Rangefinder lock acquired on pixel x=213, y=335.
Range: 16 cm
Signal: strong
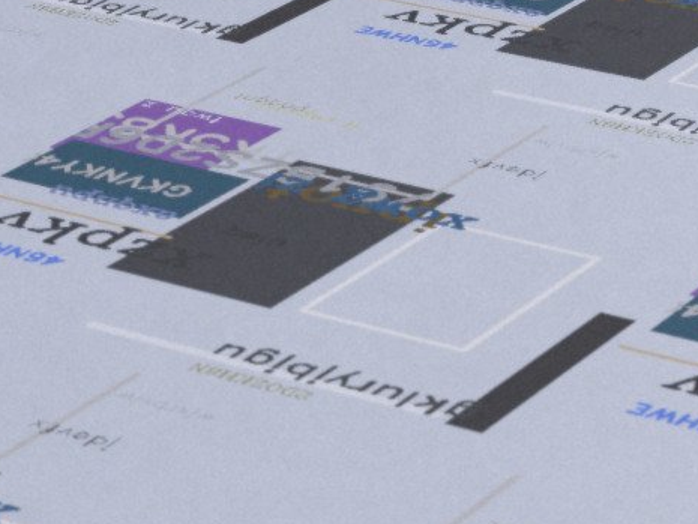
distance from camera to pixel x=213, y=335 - 16 cm
